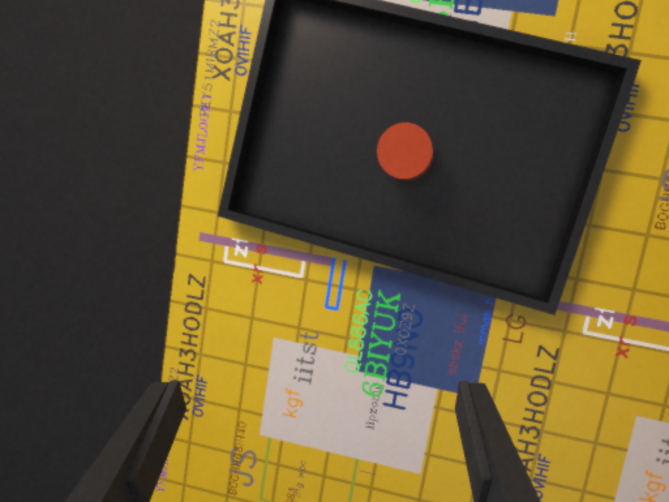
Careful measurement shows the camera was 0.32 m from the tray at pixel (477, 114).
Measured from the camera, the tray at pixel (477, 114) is 0.32 m away.
